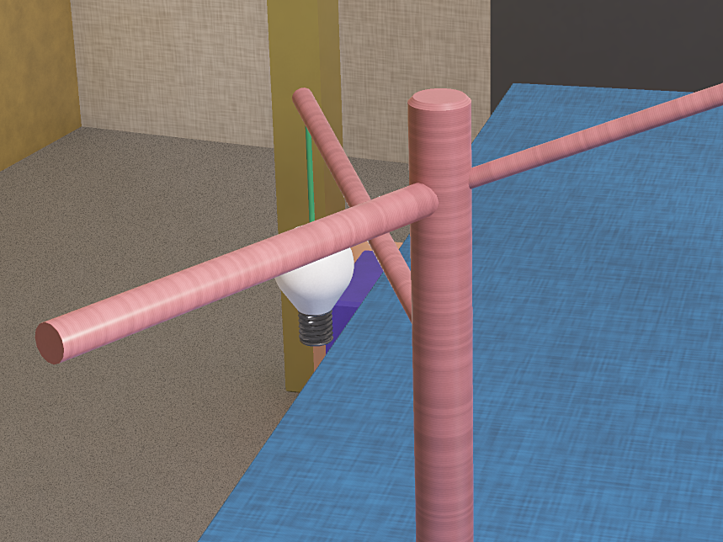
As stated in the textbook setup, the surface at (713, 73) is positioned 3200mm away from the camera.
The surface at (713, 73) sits 3200mm from the camera.
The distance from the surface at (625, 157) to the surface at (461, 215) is 1231mm.
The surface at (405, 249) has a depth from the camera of 1734mm.
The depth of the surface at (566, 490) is 1297mm.
